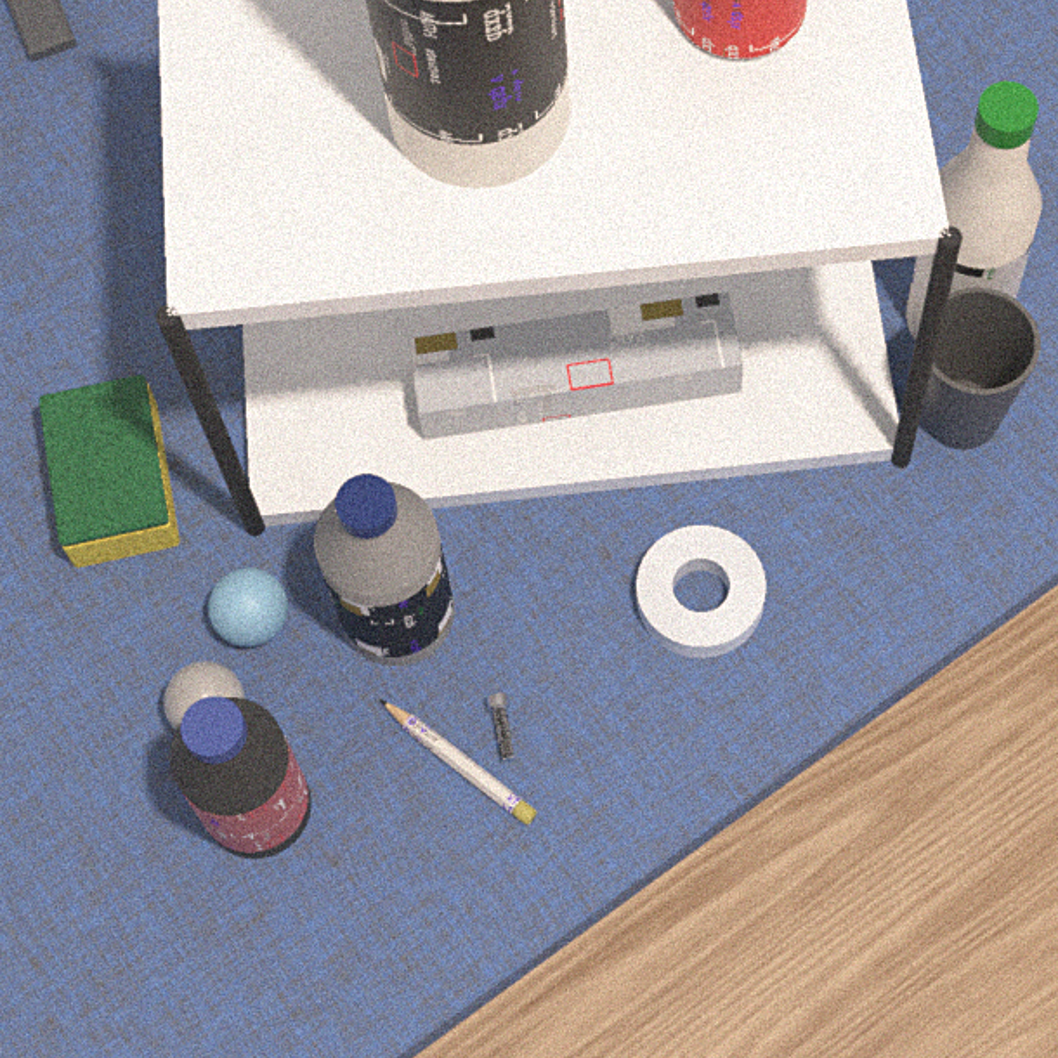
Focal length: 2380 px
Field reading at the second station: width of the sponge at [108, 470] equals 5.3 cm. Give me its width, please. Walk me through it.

Real span = 5.3 cm (your figure)
Answer: 5.3 cm
